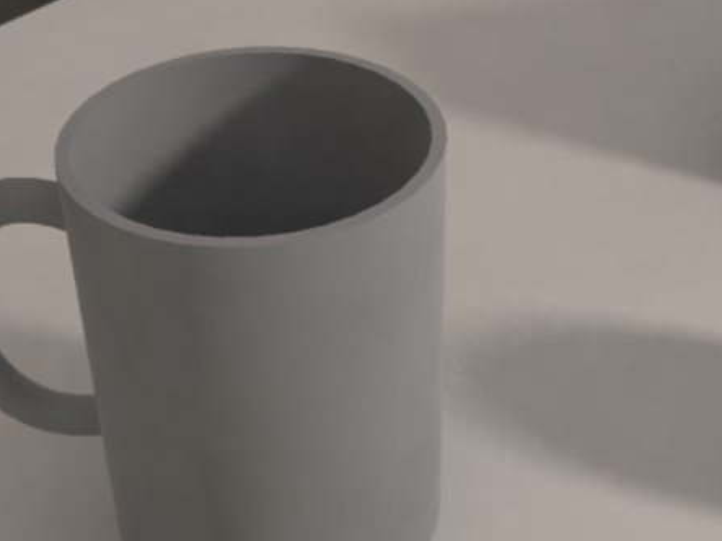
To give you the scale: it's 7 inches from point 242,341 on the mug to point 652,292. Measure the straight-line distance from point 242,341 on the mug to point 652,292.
7 inches
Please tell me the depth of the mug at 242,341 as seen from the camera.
10.1 inches
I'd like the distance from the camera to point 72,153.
10.8 inches
